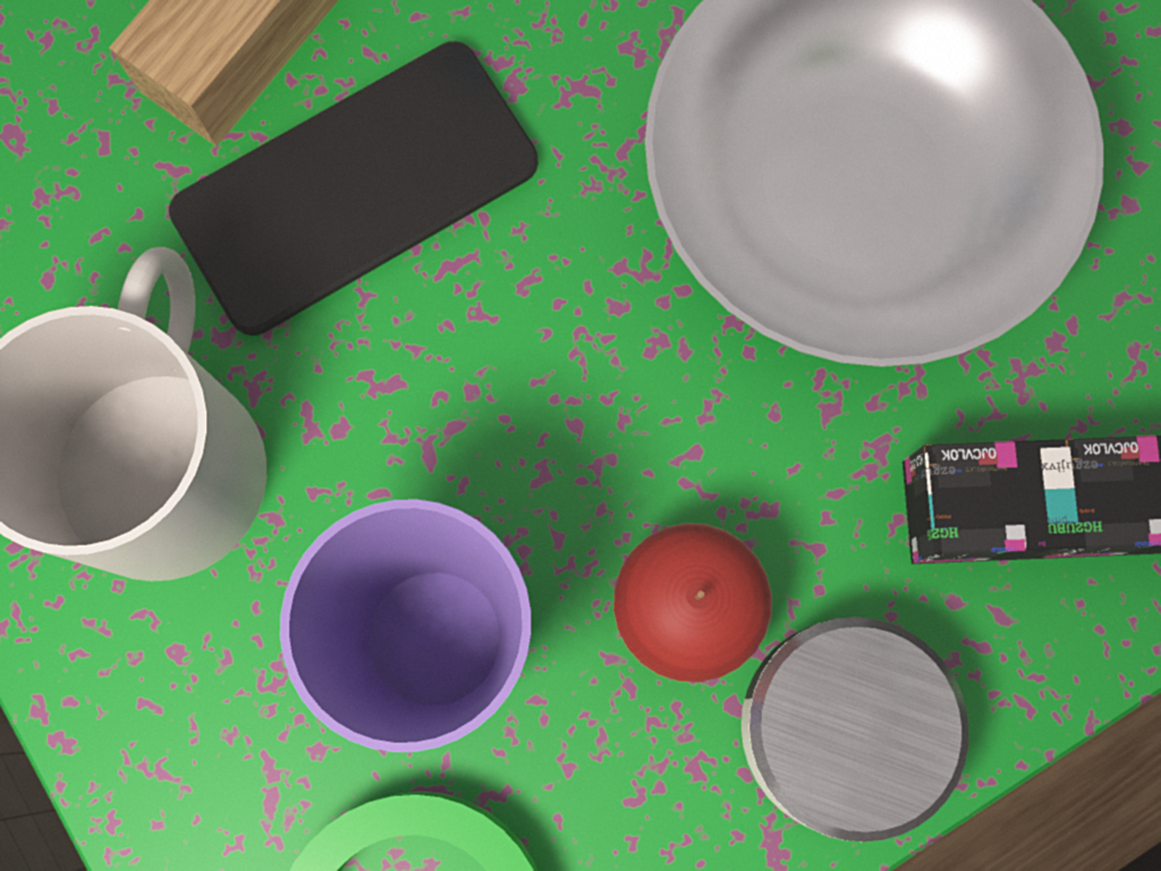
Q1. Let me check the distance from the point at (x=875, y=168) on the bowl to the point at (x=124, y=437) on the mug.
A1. approximately 34.4 centimetres

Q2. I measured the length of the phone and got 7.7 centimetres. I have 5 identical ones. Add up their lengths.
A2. 38.5 centimetres

